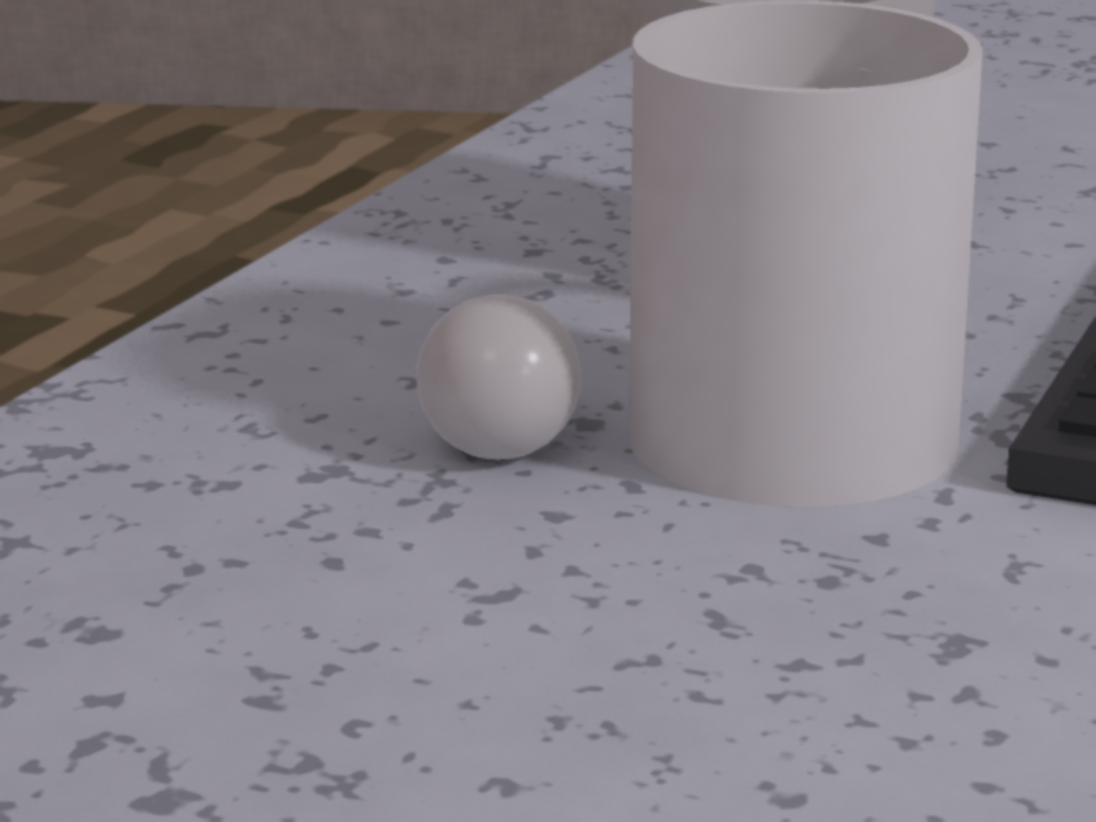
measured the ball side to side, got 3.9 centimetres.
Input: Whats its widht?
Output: 3.9 centimetres.
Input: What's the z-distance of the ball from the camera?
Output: Approx. 65.9 centimetres.
